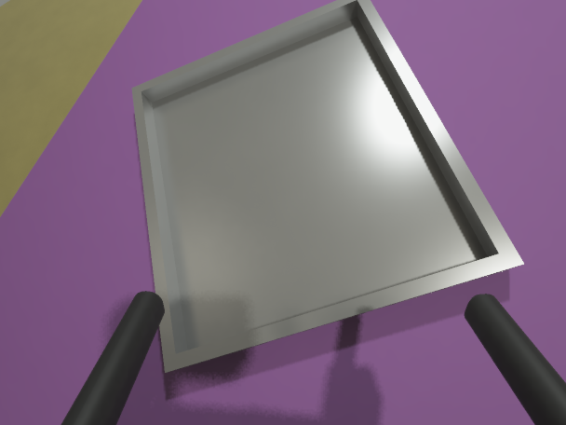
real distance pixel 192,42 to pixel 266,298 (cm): 22.1
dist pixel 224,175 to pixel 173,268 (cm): 6.8
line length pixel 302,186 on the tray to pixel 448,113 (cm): 10
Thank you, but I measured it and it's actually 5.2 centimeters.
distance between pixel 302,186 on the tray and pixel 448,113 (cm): 5.2
